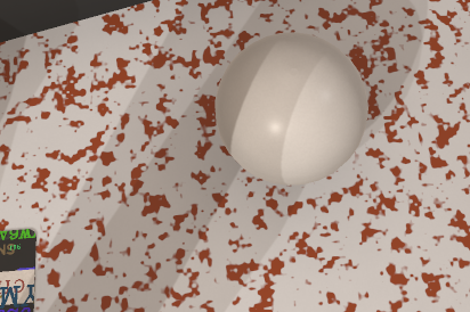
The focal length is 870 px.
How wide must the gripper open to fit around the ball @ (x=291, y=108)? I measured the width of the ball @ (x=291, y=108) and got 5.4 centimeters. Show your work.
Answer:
Actual size ≈ 5.4 cm, as given
No estimate is needed, so the answer is 5.4 cm.
